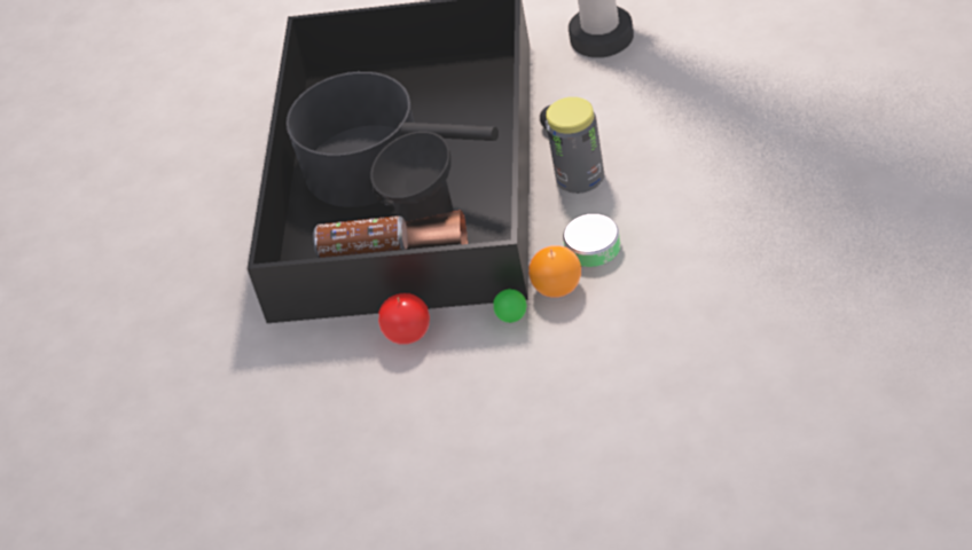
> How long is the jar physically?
0.15 m
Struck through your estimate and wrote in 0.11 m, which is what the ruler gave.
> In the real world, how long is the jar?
0.11 m
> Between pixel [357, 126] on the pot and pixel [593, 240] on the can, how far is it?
0.38 m
